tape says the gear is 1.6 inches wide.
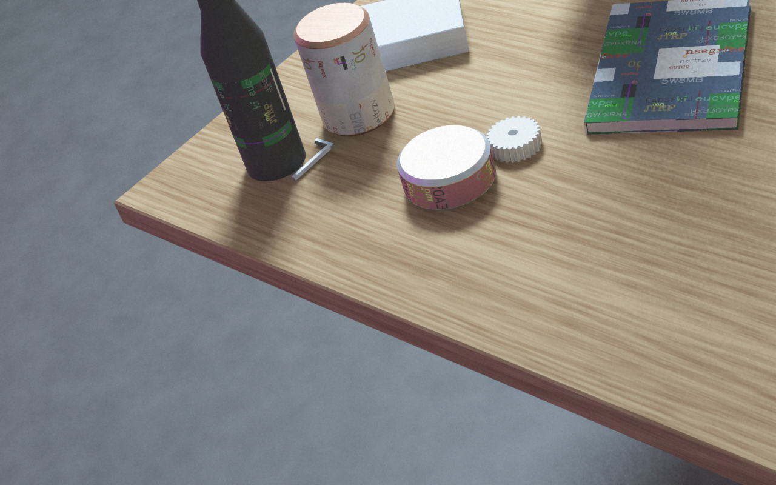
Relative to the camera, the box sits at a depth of 45.5 inches.
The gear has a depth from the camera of 40.2 inches.
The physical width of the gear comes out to 1.6 inches.
